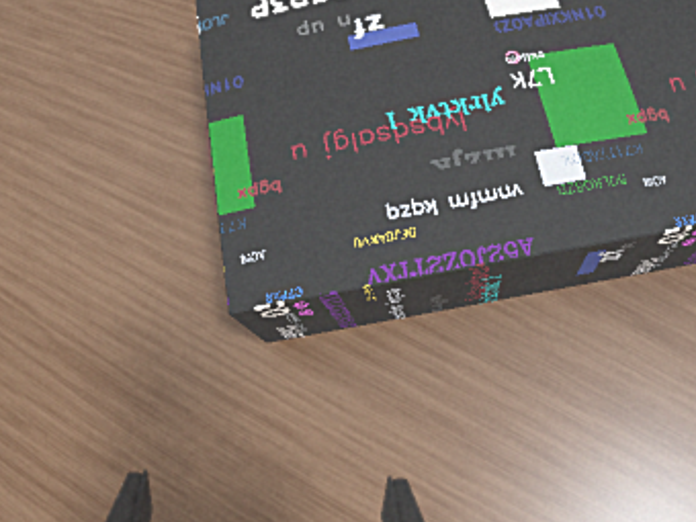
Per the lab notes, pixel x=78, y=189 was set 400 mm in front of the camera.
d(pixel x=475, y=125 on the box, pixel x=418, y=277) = 72 mm
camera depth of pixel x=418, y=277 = 288 mm
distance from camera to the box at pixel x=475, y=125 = 304 mm
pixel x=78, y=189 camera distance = 400 mm
